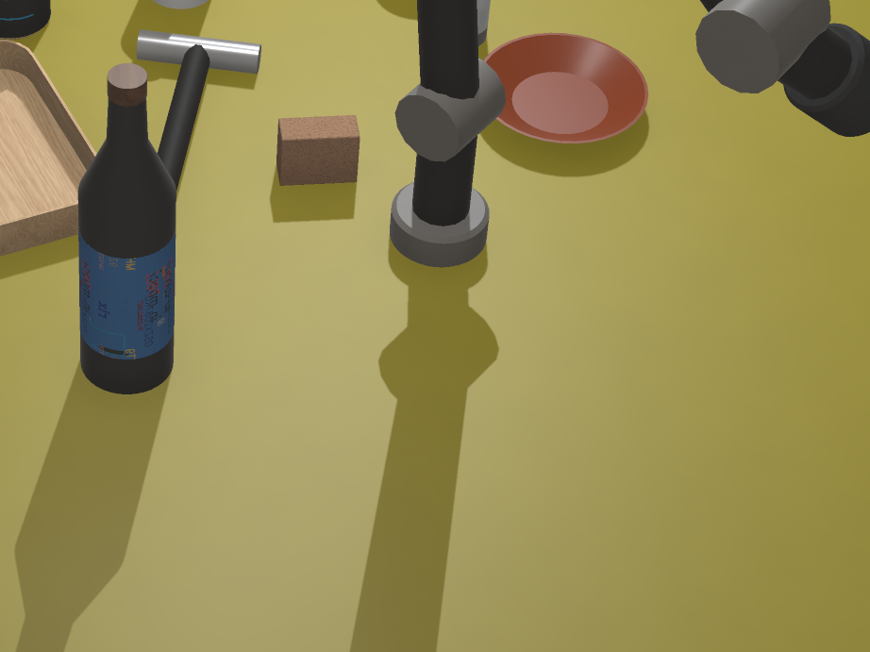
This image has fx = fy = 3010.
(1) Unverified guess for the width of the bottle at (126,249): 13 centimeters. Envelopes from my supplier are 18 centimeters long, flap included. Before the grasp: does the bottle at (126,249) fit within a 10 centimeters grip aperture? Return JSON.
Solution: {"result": true}
